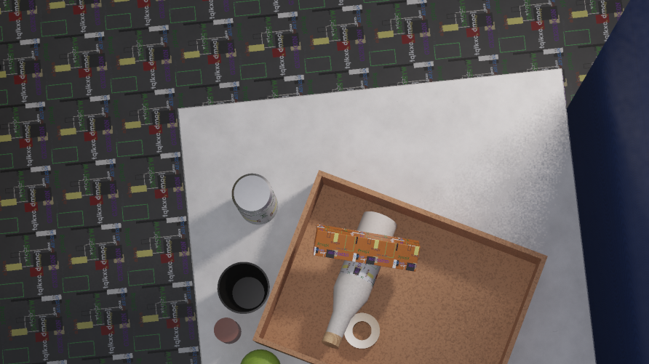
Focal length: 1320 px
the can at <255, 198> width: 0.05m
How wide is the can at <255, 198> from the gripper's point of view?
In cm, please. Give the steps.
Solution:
Real size = 5.0 cm (your figure)
So the width is 5.0 cm.
